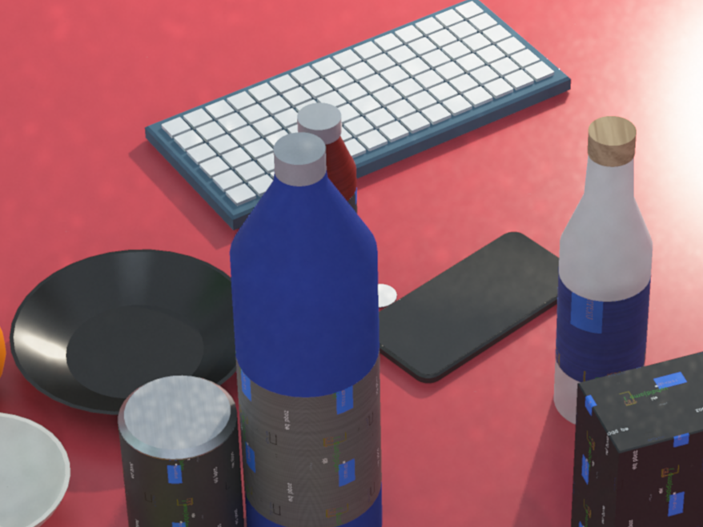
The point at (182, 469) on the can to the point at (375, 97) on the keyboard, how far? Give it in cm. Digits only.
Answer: 50
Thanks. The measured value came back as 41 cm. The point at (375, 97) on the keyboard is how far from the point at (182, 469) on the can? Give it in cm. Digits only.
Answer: 41
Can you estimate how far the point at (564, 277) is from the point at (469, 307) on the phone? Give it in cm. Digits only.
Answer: 13
